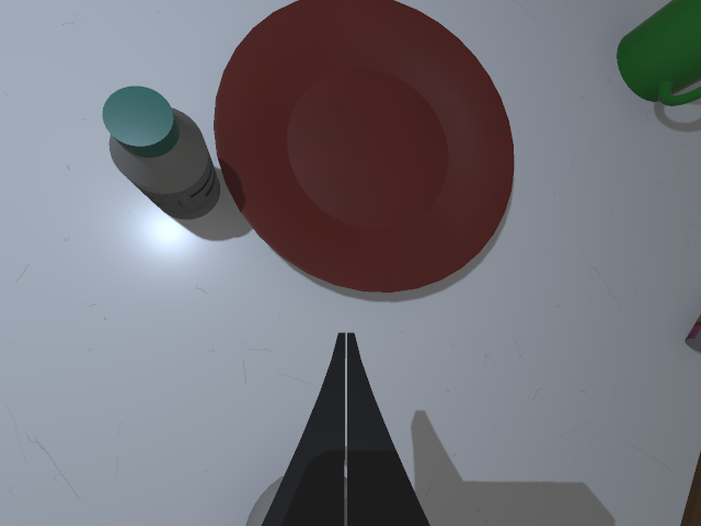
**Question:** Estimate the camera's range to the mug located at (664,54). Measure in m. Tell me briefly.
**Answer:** 0.349m from the camera.

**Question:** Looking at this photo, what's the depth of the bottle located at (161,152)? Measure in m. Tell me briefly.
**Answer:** About 0.175m.

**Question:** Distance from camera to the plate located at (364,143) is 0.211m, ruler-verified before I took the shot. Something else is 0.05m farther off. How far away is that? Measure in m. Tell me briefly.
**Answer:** That would be 0.261m.

